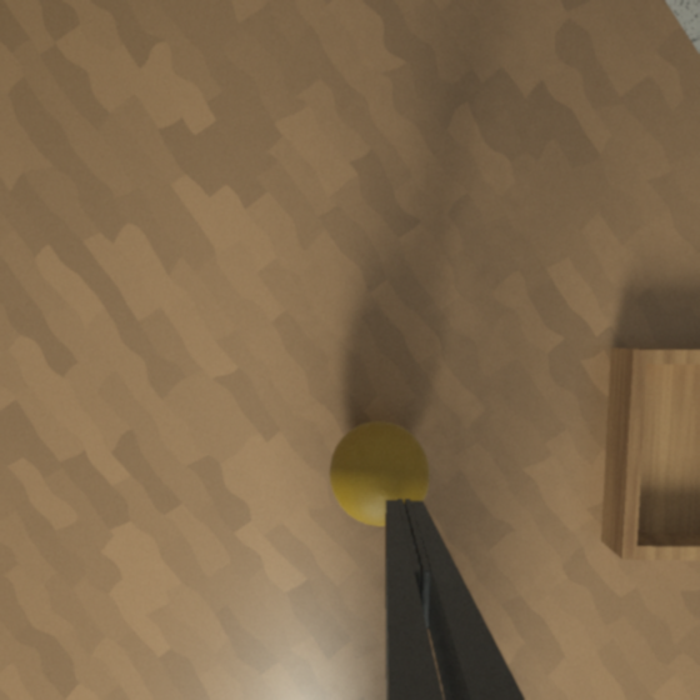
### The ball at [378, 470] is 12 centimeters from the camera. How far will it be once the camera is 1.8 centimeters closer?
It works out to 10.2 centimeters.

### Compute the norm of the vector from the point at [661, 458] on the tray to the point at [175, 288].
I get 20.2 centimeters.

